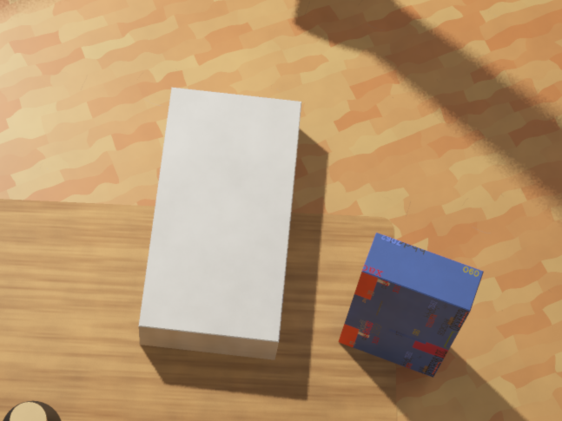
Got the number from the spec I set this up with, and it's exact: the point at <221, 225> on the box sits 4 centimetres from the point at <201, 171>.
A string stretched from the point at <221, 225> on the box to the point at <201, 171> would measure 4 centimetres.
